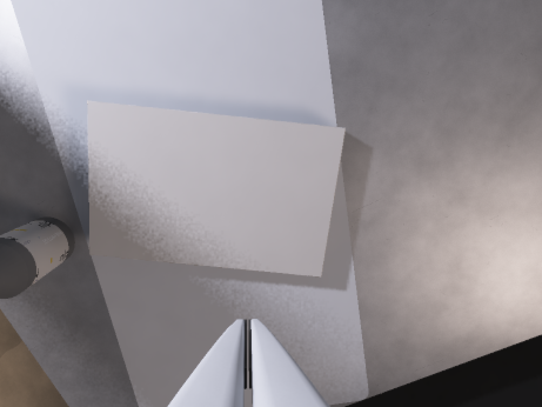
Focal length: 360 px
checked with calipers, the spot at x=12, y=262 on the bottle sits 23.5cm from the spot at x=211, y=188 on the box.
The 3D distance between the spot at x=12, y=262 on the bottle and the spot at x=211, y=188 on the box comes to 23.5cm.
